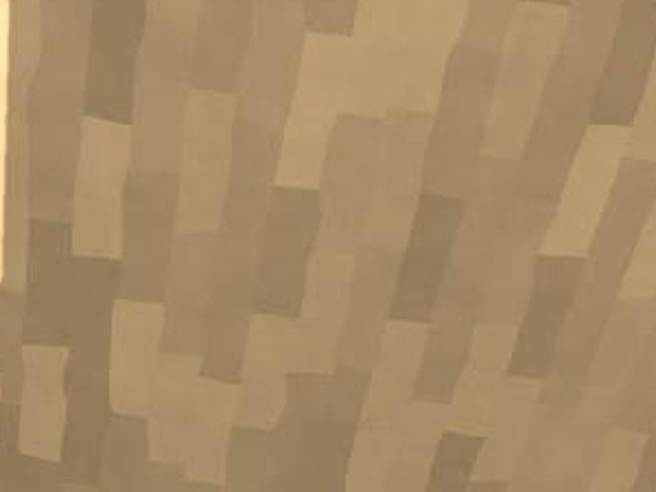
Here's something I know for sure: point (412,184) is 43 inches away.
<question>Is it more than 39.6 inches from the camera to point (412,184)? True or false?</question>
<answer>True.</answer>
